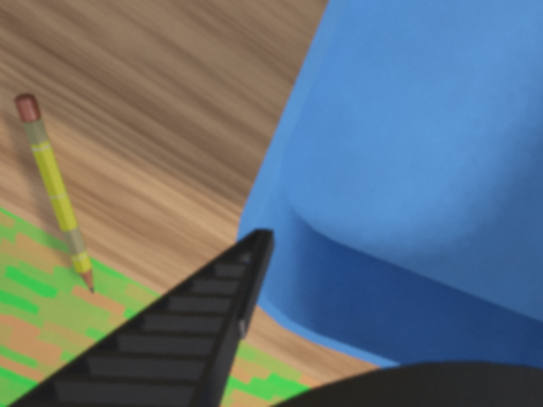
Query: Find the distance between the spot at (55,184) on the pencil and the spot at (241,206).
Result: Around 0.086 meters.
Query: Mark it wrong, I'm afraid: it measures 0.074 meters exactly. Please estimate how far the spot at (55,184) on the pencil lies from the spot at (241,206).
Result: Straight line: 0.074 meters.
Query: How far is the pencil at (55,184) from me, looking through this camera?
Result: It's 0.252 meters away.
